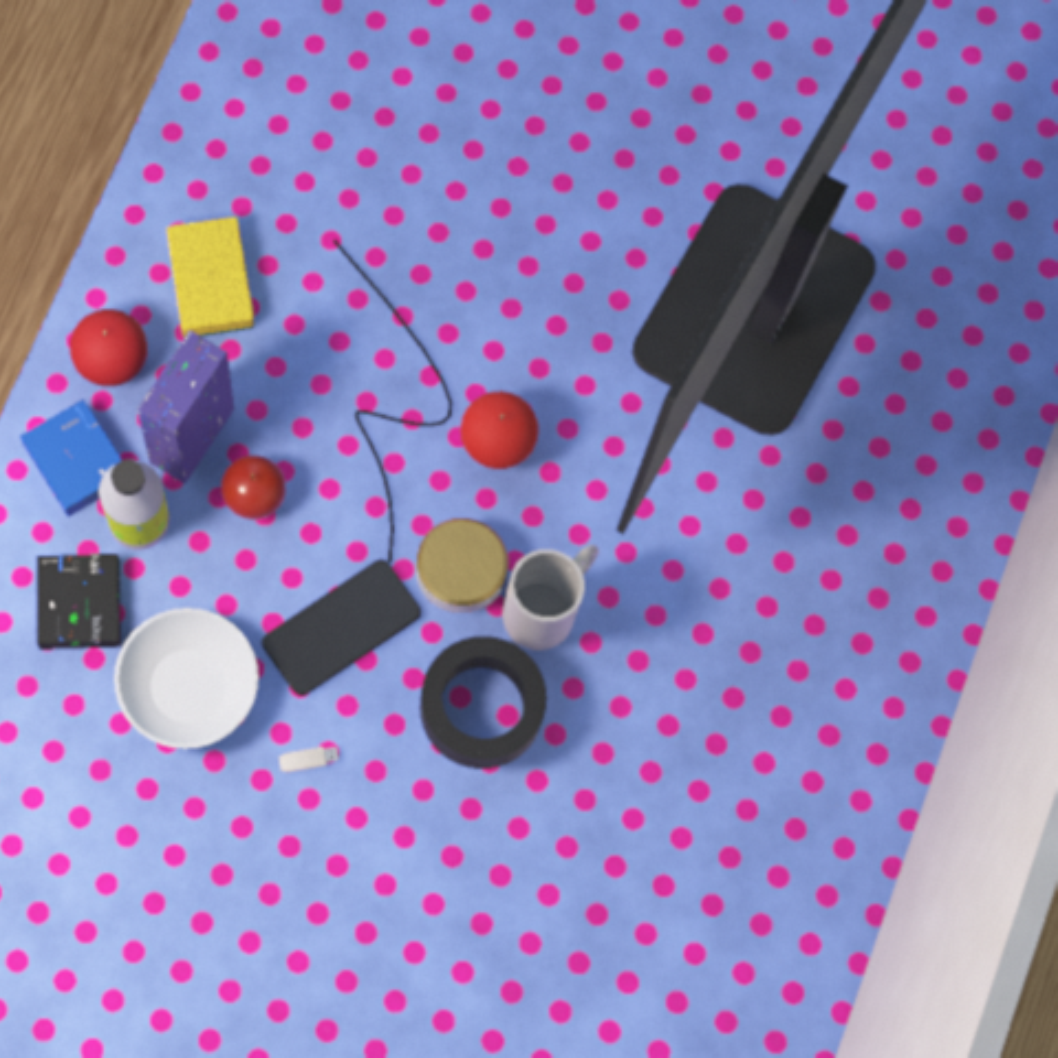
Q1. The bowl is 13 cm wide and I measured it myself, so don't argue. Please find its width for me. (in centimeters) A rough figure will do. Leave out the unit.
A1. 13

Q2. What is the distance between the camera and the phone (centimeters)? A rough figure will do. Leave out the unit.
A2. 250

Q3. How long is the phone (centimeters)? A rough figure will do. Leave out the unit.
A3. 15

